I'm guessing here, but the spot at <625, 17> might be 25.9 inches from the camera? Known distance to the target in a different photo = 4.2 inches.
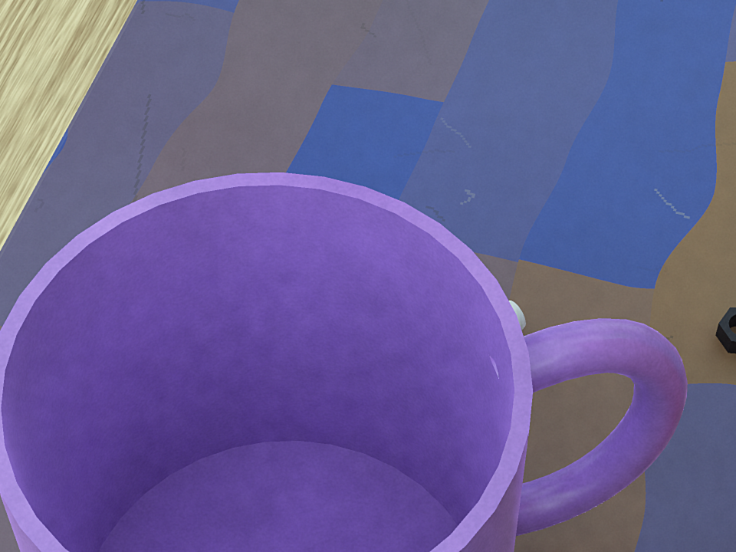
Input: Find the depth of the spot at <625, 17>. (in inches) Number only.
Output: 18.2
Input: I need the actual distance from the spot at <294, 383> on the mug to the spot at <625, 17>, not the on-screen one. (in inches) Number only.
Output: 6.4
